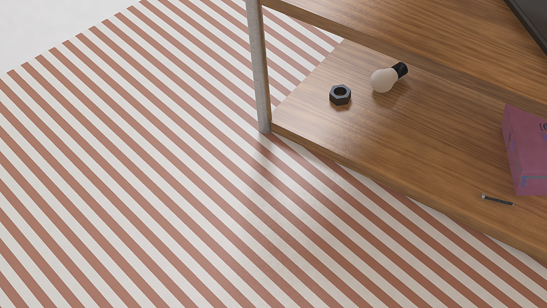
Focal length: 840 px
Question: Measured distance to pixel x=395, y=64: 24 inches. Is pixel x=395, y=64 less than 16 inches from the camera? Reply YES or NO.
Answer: NO

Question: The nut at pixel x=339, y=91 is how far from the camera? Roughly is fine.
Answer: 23 inches

